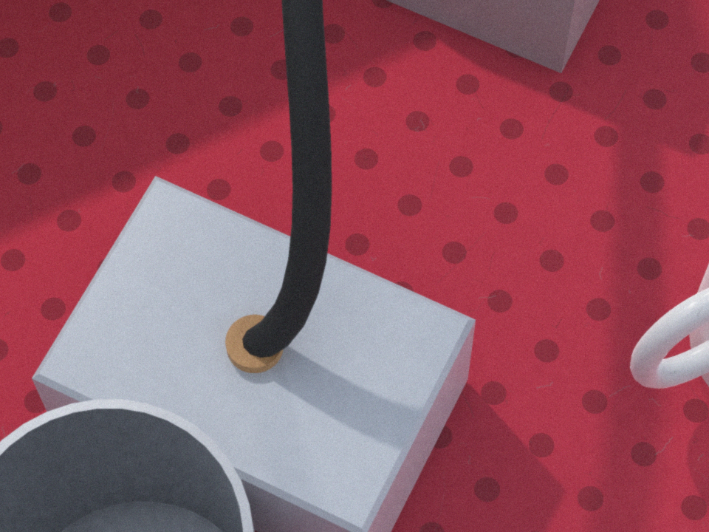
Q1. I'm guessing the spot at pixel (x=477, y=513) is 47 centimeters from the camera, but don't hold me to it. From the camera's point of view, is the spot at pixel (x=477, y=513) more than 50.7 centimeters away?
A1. yes

